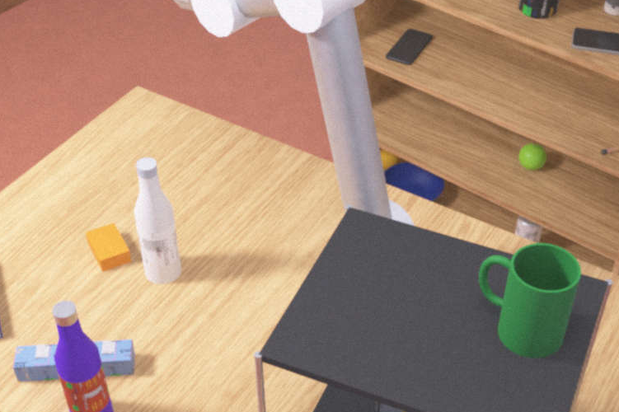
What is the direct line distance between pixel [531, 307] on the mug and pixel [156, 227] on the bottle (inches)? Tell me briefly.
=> Around 26.8 in.
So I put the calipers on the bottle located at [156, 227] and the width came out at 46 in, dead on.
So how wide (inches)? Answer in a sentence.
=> 46 in can't be right. It looks like about 2.3 in.
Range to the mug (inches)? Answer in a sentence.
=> The camera is 41.8 in from the mug.
